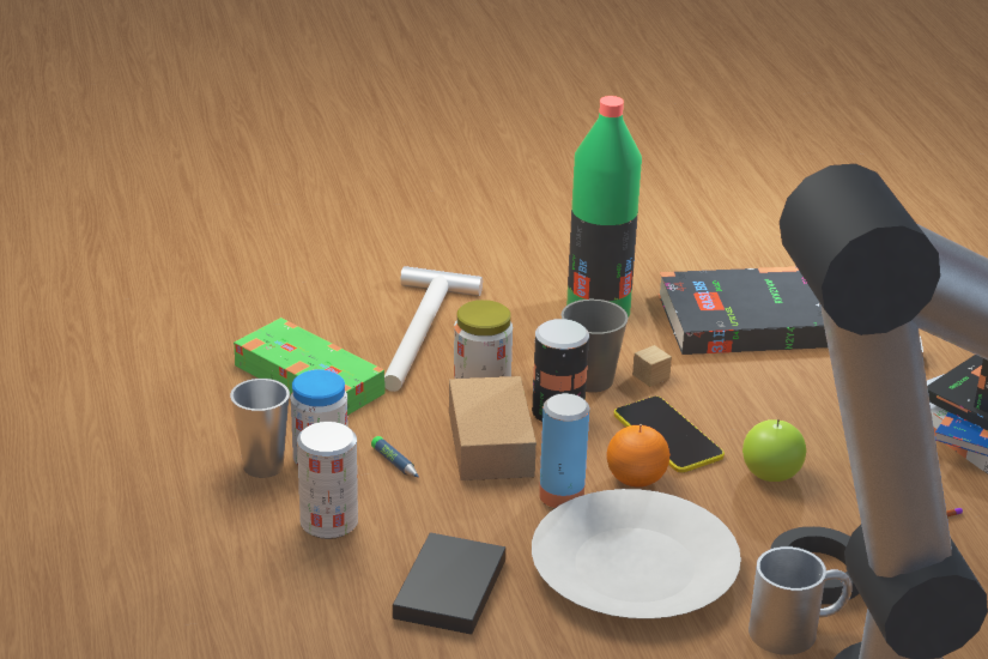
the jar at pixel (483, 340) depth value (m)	2.46
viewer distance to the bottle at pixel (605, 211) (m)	2.55
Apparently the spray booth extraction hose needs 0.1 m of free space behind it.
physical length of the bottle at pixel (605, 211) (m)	0.28
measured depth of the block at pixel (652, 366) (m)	2.52
